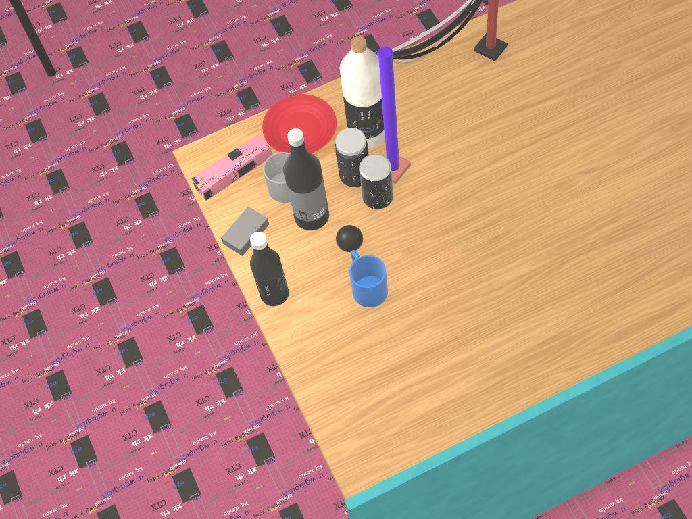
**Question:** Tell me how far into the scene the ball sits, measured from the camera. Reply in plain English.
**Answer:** The ball sits about 2.25 m away.

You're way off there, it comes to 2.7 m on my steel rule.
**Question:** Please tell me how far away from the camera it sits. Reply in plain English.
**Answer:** Depth: 2.7 m.

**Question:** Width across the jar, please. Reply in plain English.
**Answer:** 0.08 m

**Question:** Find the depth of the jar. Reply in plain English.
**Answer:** Depth: 2.71 m.

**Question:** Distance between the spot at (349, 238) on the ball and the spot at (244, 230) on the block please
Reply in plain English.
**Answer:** It comes to 0.28 m.

